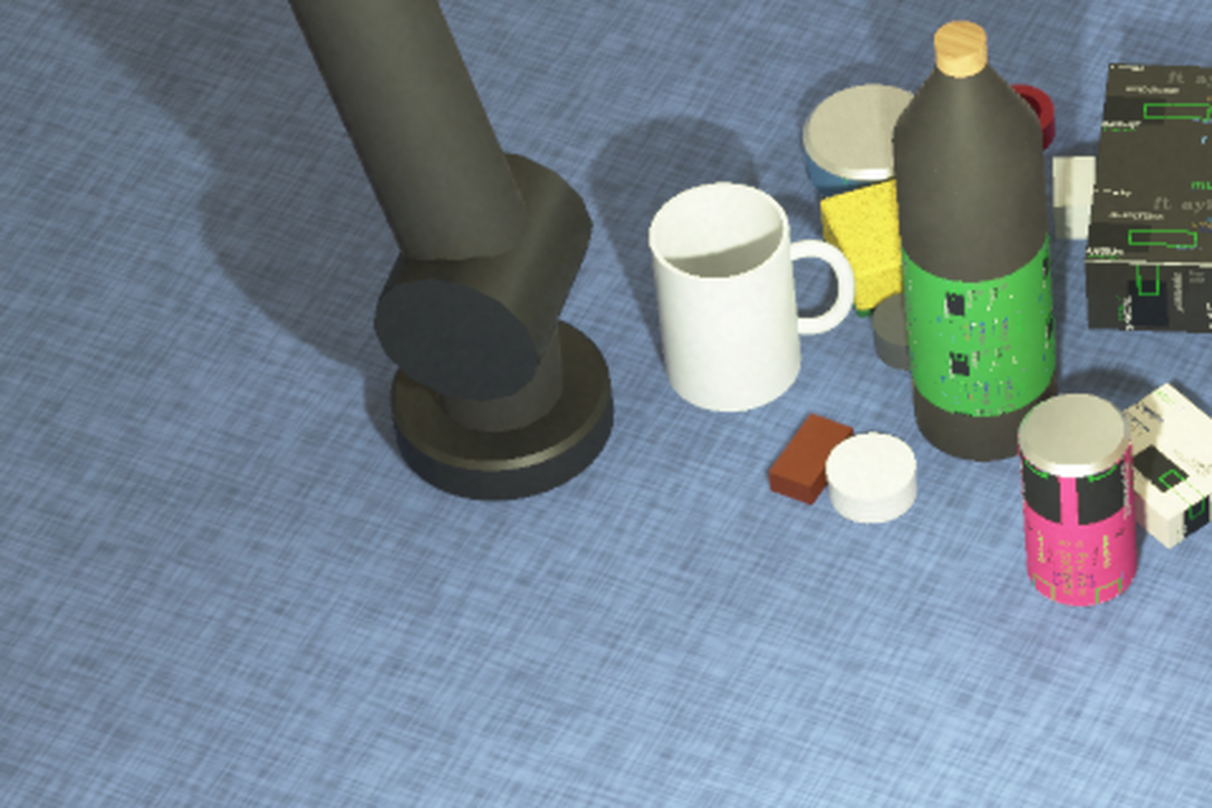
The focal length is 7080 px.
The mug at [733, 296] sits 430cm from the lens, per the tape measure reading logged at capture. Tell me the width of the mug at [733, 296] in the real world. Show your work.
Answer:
Depth ≈ 430.0 cm (your figure)
Opposite edges: (650, 234), (799, 355)
Apparent size = √((799 − 650)² + (355 − 234)²) = 192 px
Actual size = depth × apparent size ÷ focal length = 430.0 × 192 ÷ 7080 = 11.7 cm
